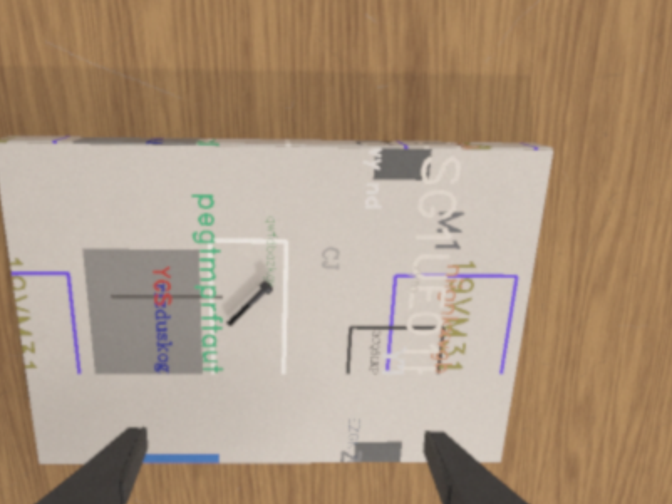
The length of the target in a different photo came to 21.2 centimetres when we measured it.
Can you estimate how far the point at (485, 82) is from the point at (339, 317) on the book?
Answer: about 11.3 centimetres
